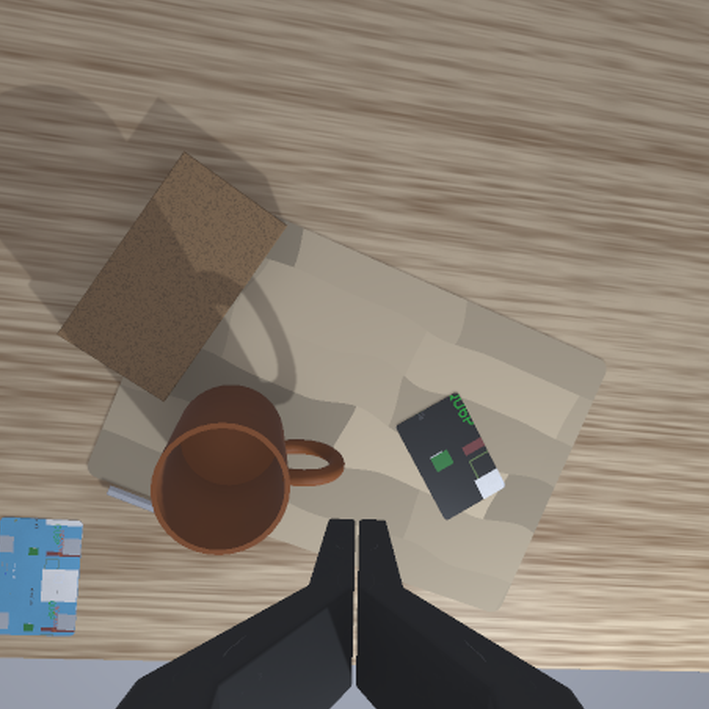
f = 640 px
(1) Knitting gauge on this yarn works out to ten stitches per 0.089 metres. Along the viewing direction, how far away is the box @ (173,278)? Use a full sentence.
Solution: The camera is separated from the box @ (173,278) by 0.418 metres.
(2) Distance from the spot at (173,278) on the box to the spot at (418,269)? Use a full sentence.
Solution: From the spot at (173,278) on the box to the spot at (418,269) it is 0.171 metres.
